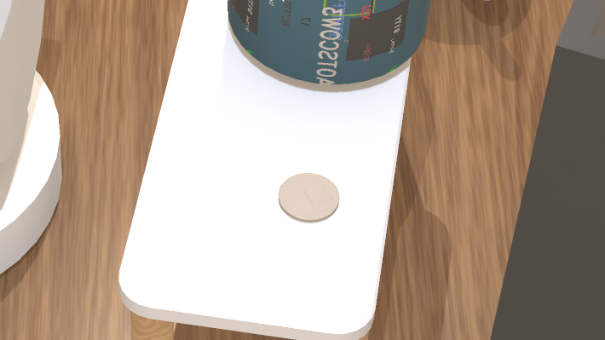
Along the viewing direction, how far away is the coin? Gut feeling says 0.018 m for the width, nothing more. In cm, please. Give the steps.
Real size ≈ 2.0 cm
Edge pixels: (279, 197), (338, 197)
Apparent size = 338 - 279 = 59 px
Focal length ≈ 1960 px
Distance = focal length · real size / apparent size = 1960 · 2.0 / 59 = 66.4 cm
